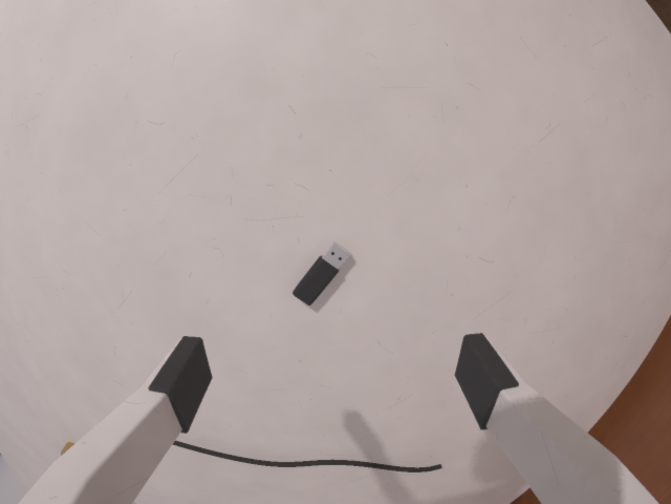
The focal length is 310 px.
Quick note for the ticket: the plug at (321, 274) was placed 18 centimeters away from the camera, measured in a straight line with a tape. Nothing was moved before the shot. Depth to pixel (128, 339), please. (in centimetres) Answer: The camera sees pixel (128, 339) at a depth of 20 centimeters.
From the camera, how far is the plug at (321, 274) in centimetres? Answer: Measured from the camera, the plug at (321, 274) is 18 centimeters away.
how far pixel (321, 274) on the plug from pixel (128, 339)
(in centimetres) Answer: The segment joining pixel (321, 274) on the plug and pixel (128, 339) has a length of 17 centimeters.
